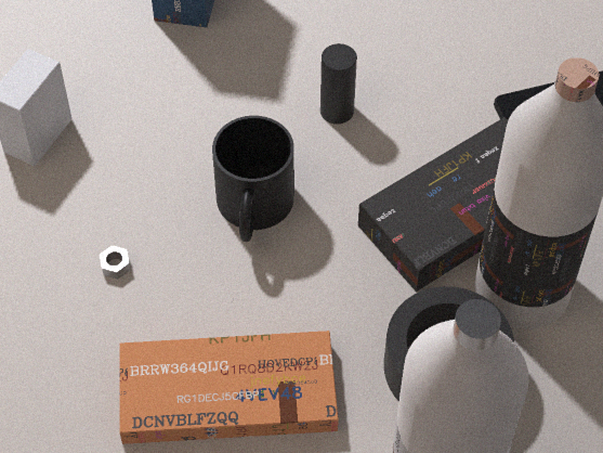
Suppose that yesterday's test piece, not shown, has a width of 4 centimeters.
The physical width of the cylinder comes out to 3 centimeters.
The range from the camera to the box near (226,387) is 121 centimeters.
